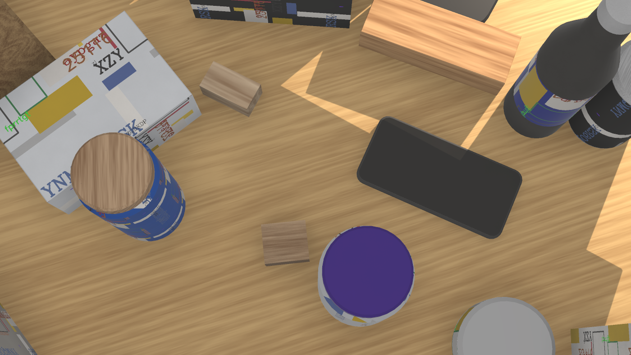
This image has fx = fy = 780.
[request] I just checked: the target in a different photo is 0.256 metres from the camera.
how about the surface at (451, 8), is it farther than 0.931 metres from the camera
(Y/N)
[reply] N
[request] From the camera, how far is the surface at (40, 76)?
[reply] ~0.696 metres
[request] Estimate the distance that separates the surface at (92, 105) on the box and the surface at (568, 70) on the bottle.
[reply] ~0.402 metres
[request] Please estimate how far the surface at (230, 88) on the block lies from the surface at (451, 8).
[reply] ~0.231 metres
